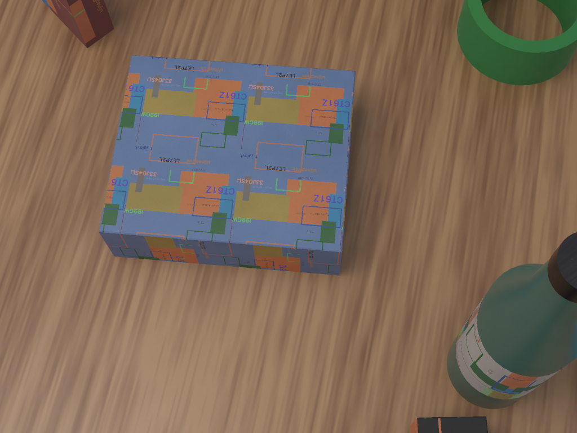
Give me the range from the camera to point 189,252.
It's about 61.6 centimetres away.
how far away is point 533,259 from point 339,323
Estimated: 15.2 centimetres.
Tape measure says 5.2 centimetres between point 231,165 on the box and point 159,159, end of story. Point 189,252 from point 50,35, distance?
Straight line: 23.9 centimetres.
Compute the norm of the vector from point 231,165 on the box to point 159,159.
5.2 centimetres
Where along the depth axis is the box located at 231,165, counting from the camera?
It's 61.3 centimetres away.
